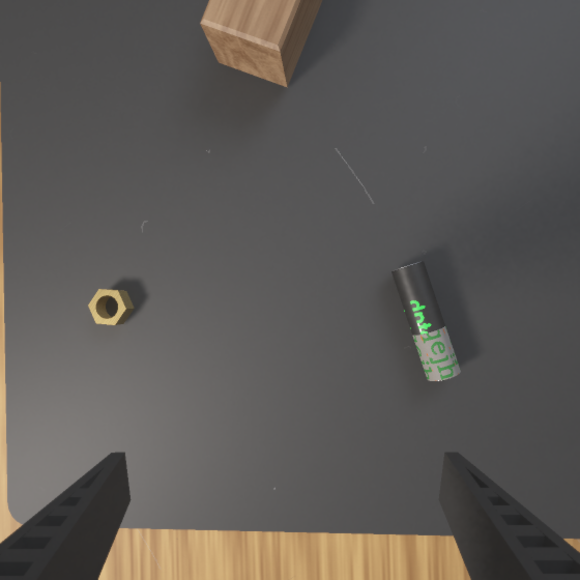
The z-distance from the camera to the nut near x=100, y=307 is 20 cm.
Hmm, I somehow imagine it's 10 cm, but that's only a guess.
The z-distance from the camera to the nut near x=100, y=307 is 20 cm.
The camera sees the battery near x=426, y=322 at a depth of 17 cm.
